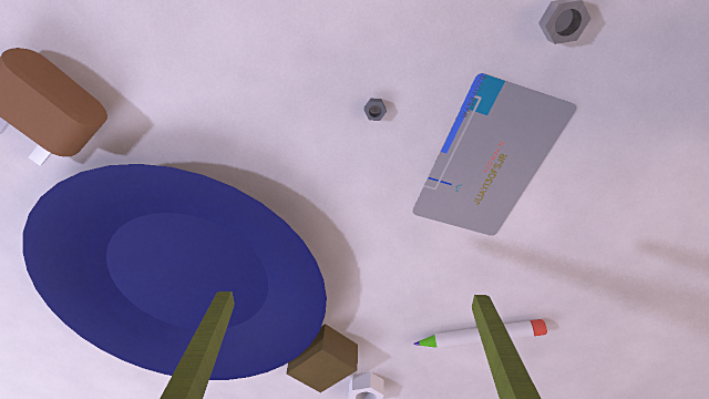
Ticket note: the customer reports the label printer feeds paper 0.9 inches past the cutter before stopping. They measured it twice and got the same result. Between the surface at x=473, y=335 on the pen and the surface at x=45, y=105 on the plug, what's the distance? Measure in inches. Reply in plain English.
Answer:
Somewhere around 11 inches.
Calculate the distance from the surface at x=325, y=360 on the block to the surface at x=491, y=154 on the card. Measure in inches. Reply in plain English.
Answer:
About 7 inches apart.
